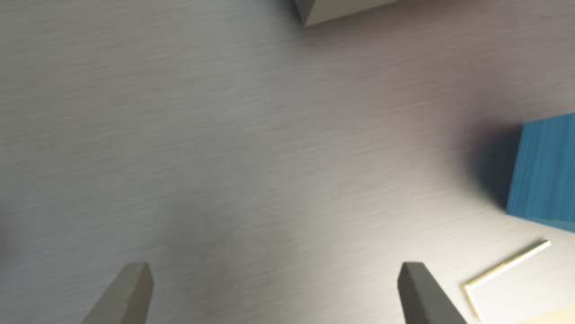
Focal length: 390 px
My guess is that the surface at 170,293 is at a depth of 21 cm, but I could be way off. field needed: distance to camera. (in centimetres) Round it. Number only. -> 16
